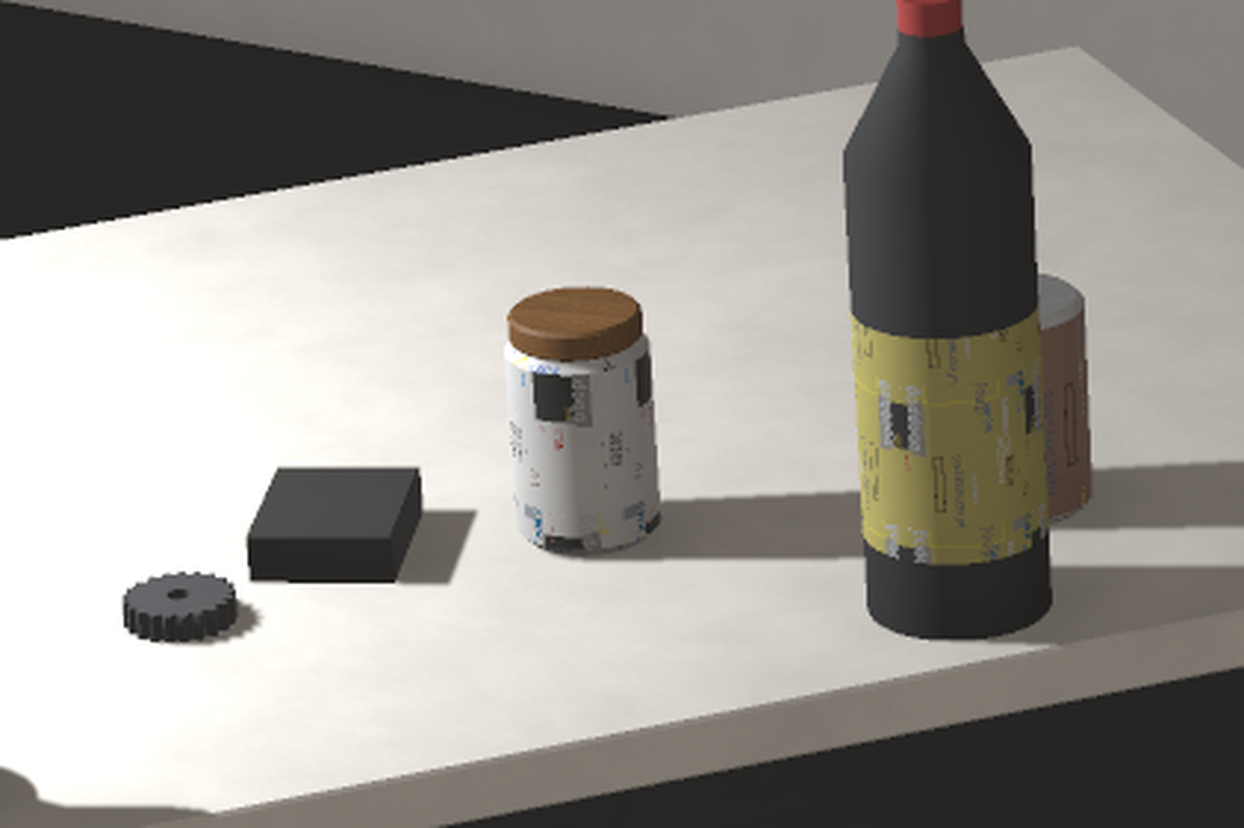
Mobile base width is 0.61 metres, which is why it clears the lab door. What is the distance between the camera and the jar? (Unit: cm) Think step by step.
True span ≈ 6.9 cm
Edge pixels: (512, 426), (653, 416)
Span in the image = √((653 - 512)² + (426 - 416)²) = 141 px
Focal length ≈ 6980 px
Depth = focal length × true span / span in the image = 6980 × 6.9 / 141 = 341.6 cm
